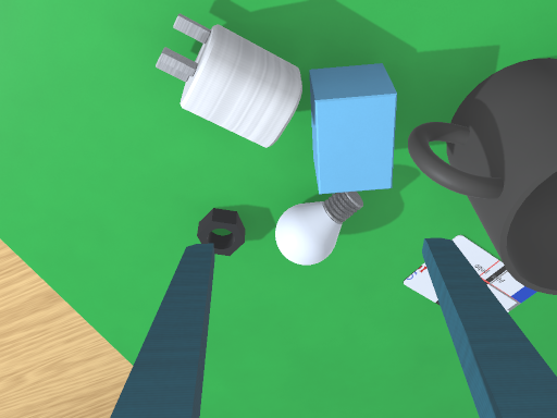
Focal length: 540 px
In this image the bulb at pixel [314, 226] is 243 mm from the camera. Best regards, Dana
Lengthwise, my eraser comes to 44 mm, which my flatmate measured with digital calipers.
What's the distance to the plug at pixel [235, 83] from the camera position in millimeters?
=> 190 mm
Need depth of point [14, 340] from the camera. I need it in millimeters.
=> 1040 mm
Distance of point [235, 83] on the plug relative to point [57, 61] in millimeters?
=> 82 mm
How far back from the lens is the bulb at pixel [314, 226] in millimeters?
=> 243 mm
